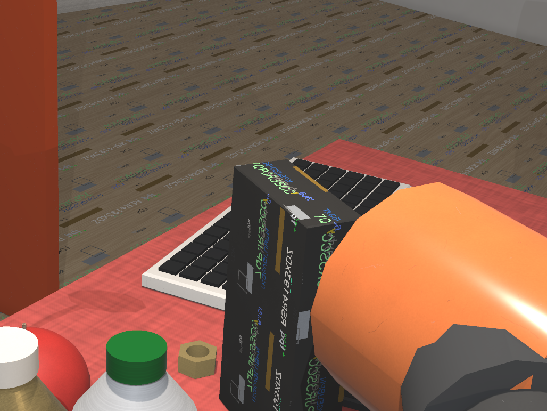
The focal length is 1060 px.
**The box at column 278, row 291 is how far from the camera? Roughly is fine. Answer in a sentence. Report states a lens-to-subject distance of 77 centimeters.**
Along the camera's viewing axis, the box at column 278, row 291 is 77 centimeters out.

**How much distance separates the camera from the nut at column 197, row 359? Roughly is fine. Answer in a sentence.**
The camera sees the nut at column 197, row 359 at a depth of 92 centimeters.

